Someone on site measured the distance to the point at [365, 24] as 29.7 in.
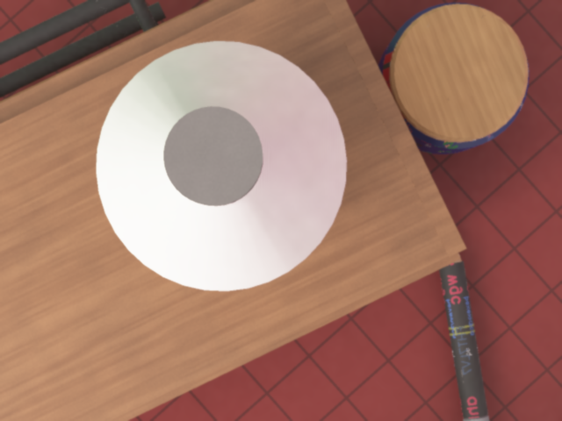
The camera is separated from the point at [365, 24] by 29.7 in.
